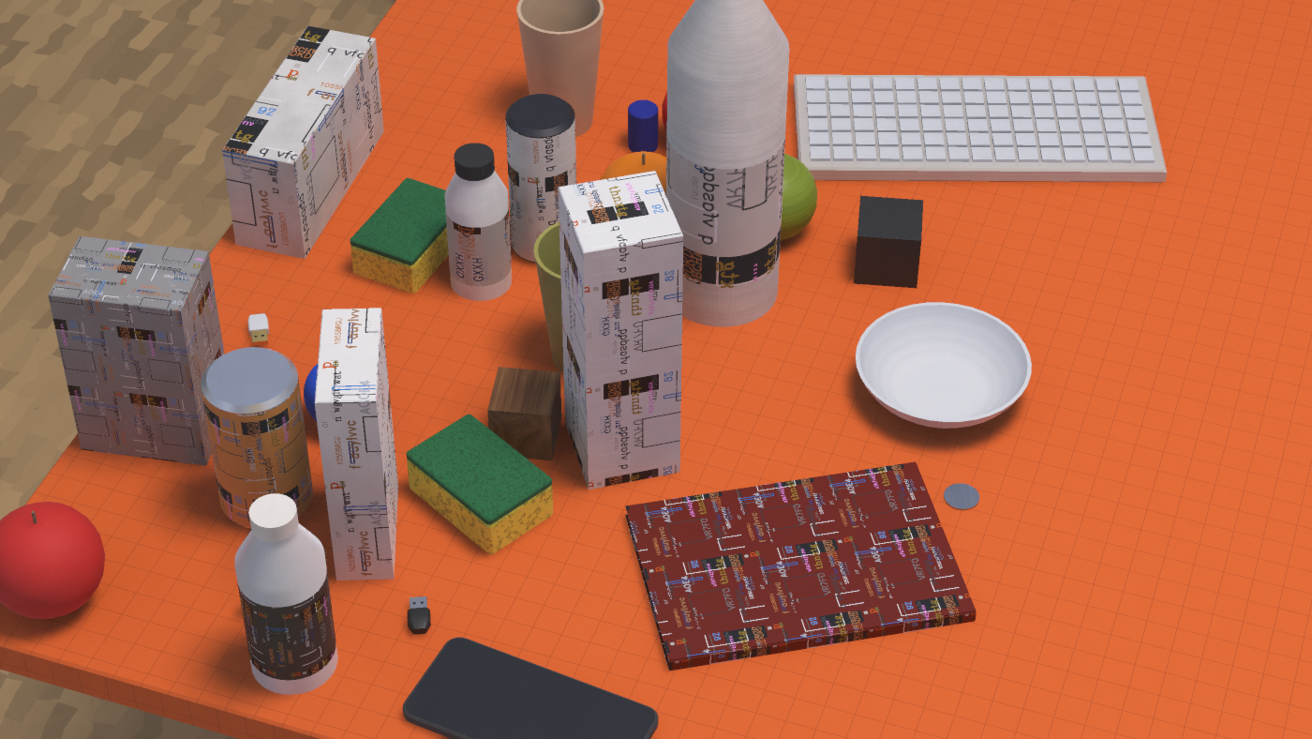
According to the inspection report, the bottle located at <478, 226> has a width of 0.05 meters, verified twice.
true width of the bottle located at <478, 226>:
0.05 meters.
